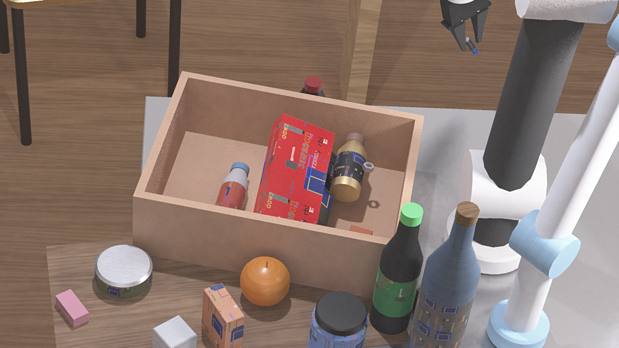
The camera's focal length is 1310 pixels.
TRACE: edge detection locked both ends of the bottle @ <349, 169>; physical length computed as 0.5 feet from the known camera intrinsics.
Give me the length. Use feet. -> 0.5
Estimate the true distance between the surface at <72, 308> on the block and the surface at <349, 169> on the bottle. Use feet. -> 2.1
